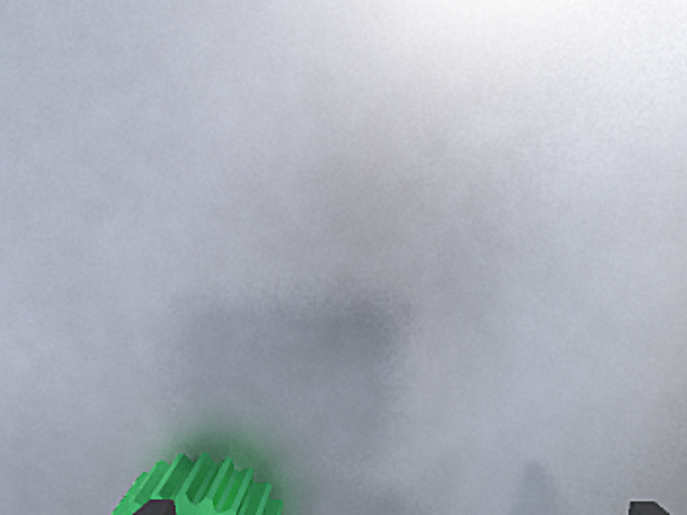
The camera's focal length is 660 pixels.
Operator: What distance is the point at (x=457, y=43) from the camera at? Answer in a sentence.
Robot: The point at (x=457, y=43) has a depth from the camera of 154 mm.
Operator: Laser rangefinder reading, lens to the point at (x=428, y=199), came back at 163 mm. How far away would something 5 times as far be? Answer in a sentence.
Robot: That comes to 815 mm.
